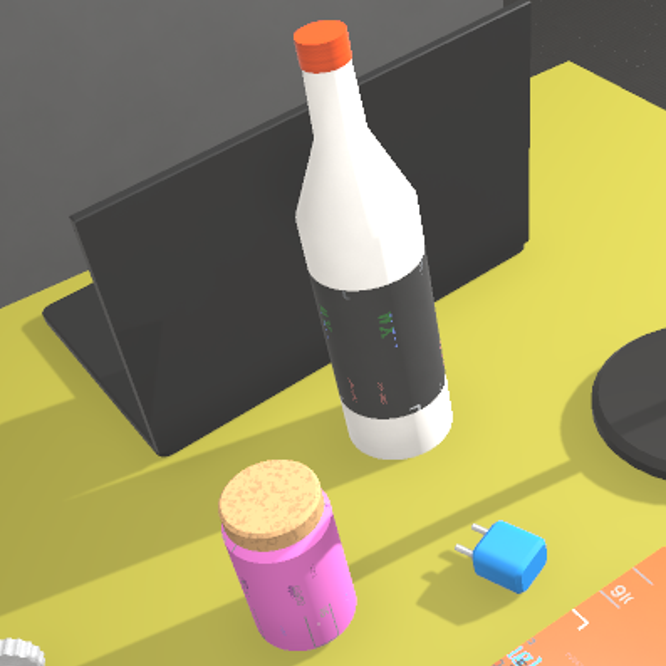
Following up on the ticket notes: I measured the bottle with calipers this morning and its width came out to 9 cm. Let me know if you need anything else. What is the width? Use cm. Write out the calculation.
True span ≈ 9.0 cm (as stated)
Answer: 9.0 cm
